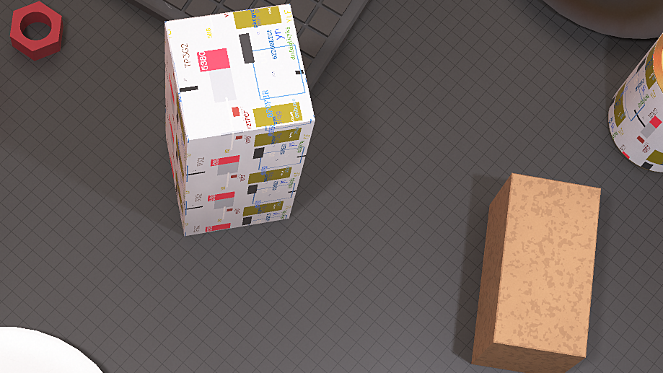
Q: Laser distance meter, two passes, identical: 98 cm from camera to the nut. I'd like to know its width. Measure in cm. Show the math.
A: Depth = 98.0 cm, as given
Endpoints: (11, 40), (62, 21)
Size in pixels = √((62 − 11)² + (40 − 21)²) = 54 px
Focal length ≈ 1460 px
Physical size = depth × size in pixels ÷ focal length = 98.0 × 54 ÷ 1460 = 3.6 cm
